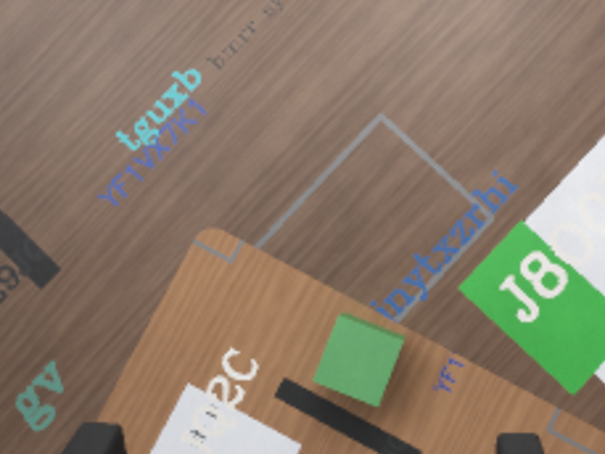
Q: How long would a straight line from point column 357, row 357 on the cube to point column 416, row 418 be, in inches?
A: Around 2 inches, point to point.
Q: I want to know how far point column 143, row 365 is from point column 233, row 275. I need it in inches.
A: They're about 2.4 inches apart.
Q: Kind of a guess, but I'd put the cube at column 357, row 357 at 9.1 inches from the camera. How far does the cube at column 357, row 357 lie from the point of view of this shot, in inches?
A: Around 13.6 inches.
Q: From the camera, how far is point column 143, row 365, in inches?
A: Close to 15.4 inches.
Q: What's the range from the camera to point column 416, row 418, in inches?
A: Around 14.6 inches.
